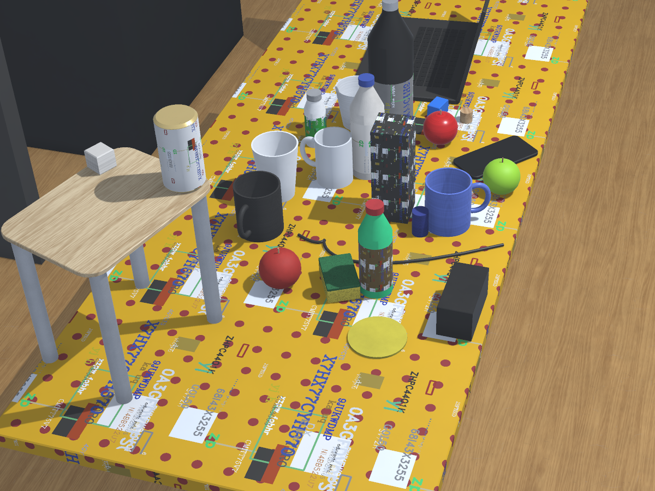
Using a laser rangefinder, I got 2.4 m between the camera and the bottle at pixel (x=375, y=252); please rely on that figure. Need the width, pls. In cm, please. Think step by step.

Depth = 240.0 cm (as stated)
Opposite edges: (358, 249), (392, 248)
Apparent size = √((392 − 358)² + (249 − 248)²) = 34 px
Focal length ≈ 1140 px
True size = depth × apparent size ÷ focal length = 240.0 × 34 ÷ 1140 = 7.2 cm
